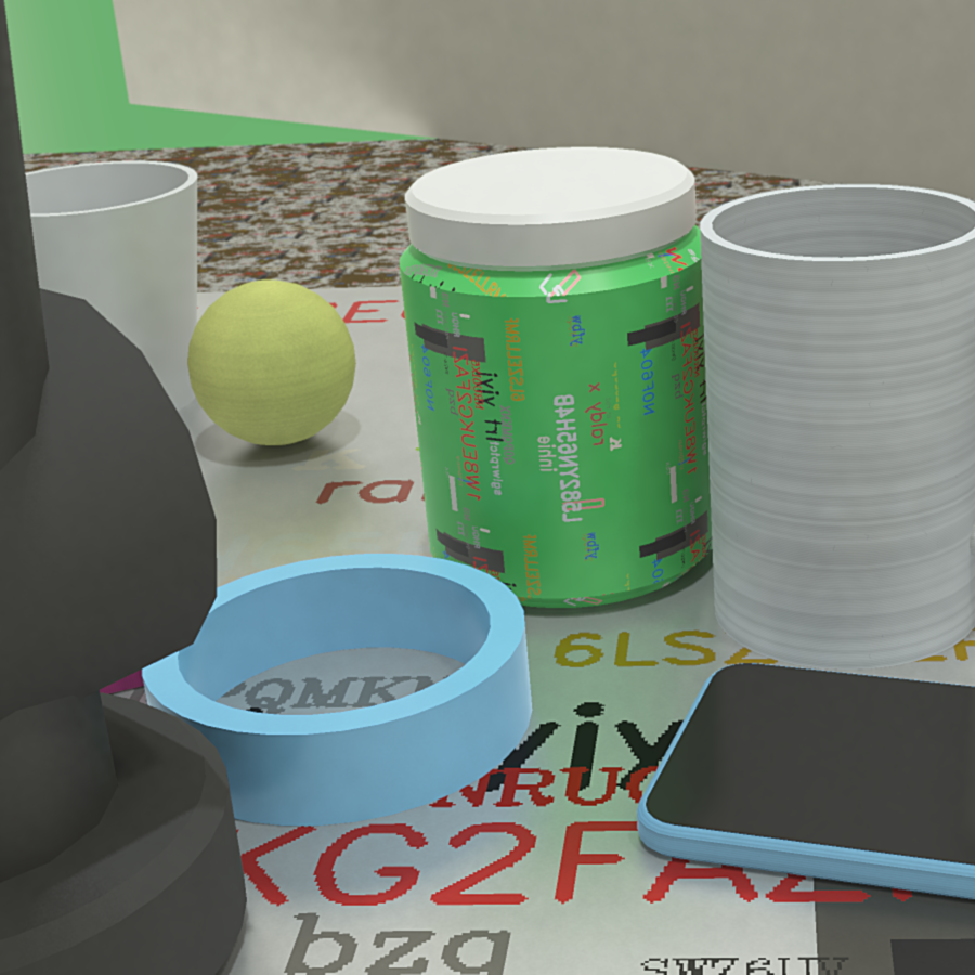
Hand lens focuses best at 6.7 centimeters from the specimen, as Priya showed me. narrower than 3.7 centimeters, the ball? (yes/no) No.
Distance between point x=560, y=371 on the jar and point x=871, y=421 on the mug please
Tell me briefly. Estimated: 8.5 centimeters.
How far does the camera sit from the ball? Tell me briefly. That's 59 centimeters.
